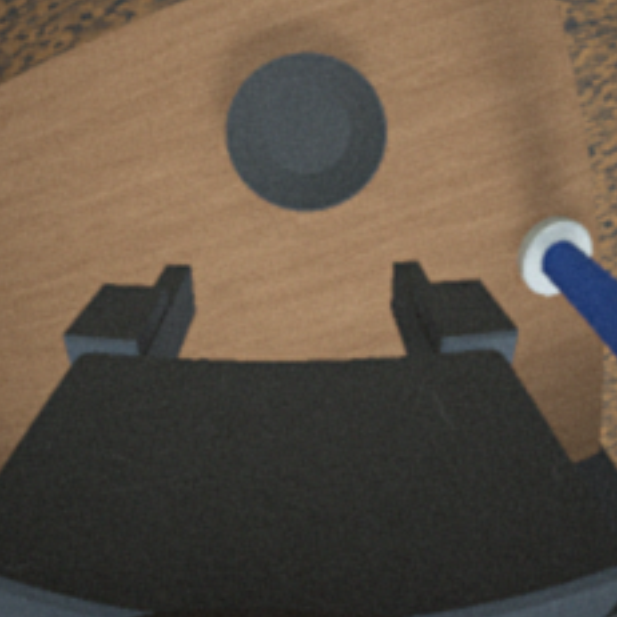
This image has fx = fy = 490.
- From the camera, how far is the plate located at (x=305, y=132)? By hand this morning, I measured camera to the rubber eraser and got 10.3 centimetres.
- 43.8 centimetres
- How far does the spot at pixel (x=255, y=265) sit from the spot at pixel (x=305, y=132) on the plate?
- 15.1 centimetres
